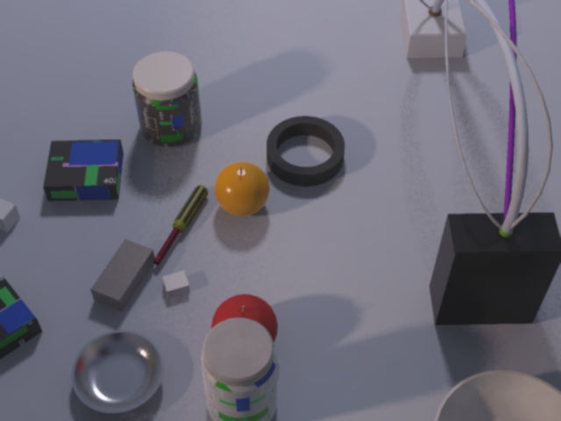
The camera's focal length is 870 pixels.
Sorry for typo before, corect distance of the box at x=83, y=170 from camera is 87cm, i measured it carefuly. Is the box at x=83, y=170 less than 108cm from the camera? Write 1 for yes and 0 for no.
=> 1
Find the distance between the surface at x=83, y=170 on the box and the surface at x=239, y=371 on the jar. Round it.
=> Around 32cm
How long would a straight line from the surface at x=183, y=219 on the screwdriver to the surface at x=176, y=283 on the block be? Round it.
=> Around 7cm
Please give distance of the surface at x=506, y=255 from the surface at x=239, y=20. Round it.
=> Around 49cm
